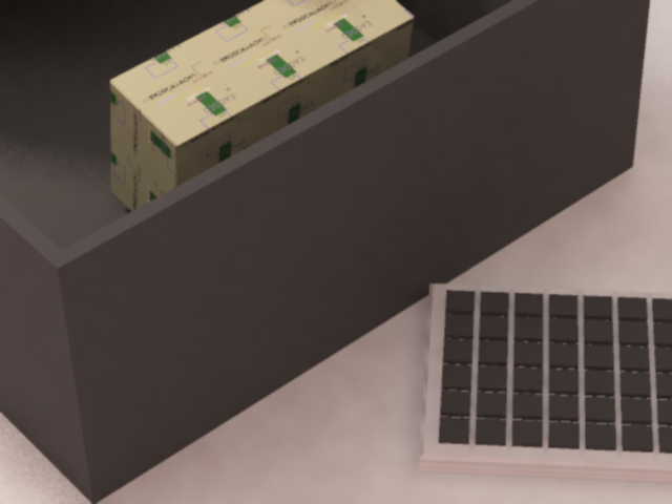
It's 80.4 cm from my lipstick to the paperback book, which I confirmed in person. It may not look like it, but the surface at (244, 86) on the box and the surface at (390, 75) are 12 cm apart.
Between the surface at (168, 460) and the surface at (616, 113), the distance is 29.5 cm.
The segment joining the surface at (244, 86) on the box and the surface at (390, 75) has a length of 12 cm.
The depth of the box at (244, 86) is 103.7 cm.
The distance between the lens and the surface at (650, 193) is 110.1 cm.
